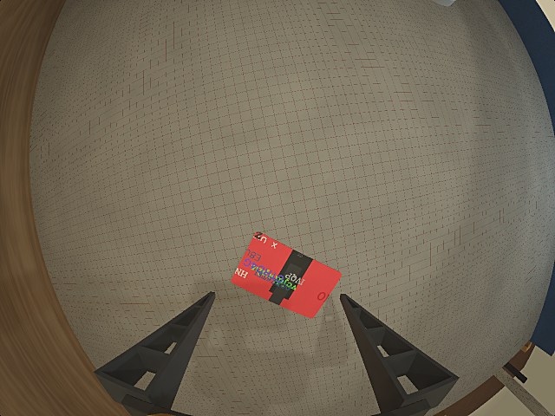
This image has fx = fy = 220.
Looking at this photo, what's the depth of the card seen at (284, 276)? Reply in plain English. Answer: The depth of the card seen at (284, 276) is 18.1 cm.
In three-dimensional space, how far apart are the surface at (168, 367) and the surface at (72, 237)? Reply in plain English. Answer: From the surface at (168, 367) to the surface at (72, 237) it is 24.2 cm.
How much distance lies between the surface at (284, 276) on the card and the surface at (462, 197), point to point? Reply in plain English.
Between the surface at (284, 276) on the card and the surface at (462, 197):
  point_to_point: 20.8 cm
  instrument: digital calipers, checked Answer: The straight-line distance between the surface at (284, 276) on the card and the surface at (462, 197) is 20.8 cm.
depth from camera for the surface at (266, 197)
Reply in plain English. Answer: The camera is separated from the surface at (266, 197) by 17.6 cm.
